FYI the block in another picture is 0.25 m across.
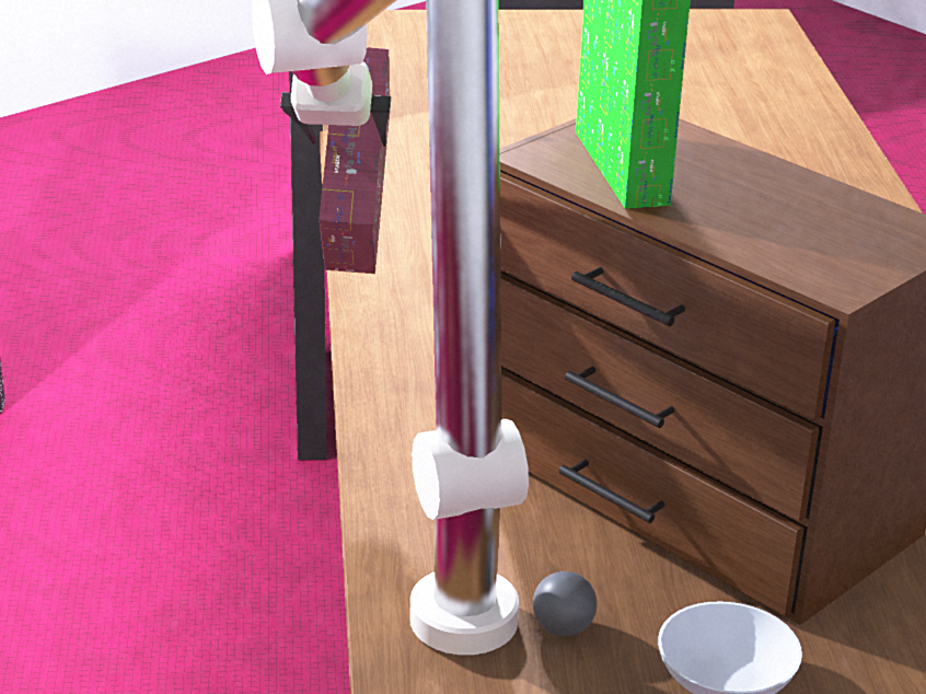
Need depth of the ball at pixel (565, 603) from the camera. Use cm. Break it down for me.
Actual size ~ 6.5 cm
Edge pixels: (533, 603), (597, 603)
Size in pixels = 597 - 533 = 64 px
Focal length ~ 1890 px
Distance from the camera = focal length * actual size / size in pixels = 1890 * 6.5 / 64 = 192.0 cm
